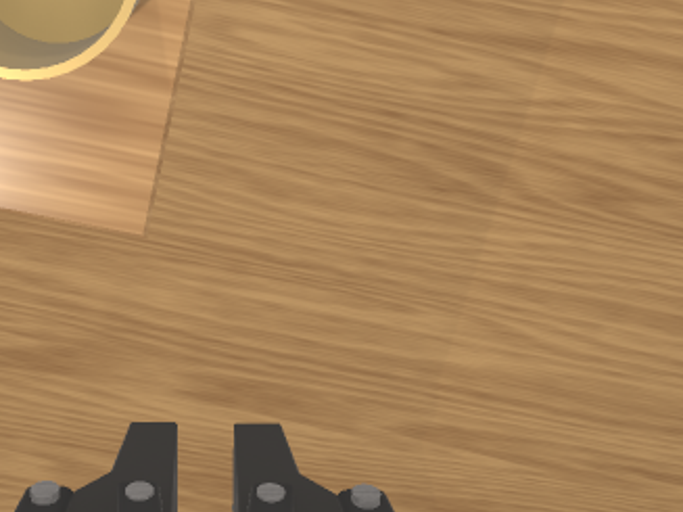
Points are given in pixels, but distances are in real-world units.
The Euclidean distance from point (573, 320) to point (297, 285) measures 38.9 cm.
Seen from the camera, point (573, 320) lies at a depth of 128.1 cm.
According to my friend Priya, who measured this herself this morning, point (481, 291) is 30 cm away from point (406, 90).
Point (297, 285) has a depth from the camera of 119.1 cm.
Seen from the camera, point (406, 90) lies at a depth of 113.2 cm.
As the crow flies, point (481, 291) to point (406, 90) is 30 cm.
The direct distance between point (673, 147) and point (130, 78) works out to 103.3 cm.
